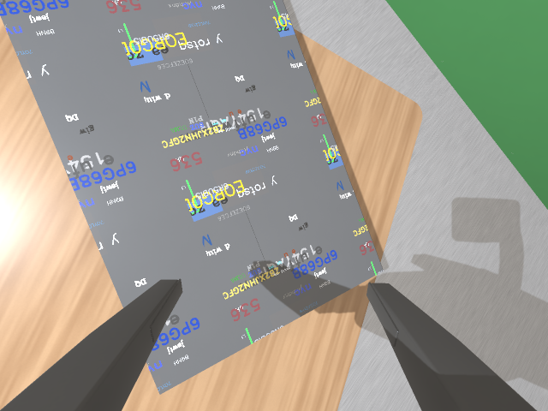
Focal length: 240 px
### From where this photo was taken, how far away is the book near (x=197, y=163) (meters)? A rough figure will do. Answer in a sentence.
The distance between the lens and the book near (x=197, y=163) is 0.14 m.

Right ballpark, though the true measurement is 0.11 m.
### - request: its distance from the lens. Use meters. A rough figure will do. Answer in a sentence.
The distance from the camera to the book near (x=197, y=163) is 0.11 m.

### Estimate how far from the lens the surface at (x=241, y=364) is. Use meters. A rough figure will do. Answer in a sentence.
The distance between the lens and the surface at (x=241, y=364) is 0.12 m.

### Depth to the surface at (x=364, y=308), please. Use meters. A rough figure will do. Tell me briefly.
The camera depth at the surface at (x=364, y=308) is 0.14 m.

